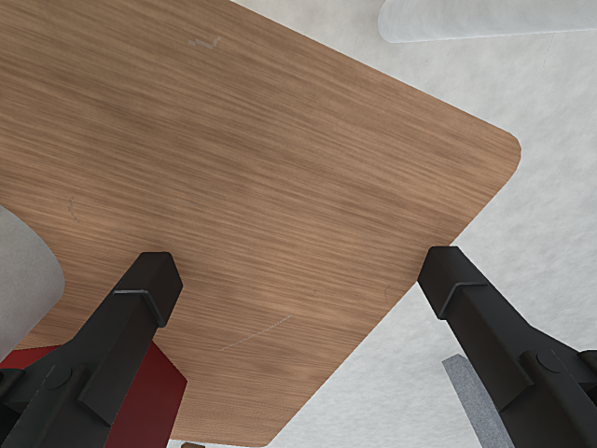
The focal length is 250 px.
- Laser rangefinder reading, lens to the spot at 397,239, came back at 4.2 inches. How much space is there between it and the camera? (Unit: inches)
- It's 4.2 inches, as stated.
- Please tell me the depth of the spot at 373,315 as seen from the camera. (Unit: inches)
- Depth: 5.3 inches.
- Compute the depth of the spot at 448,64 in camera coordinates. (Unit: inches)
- It's 28.6 inches away.
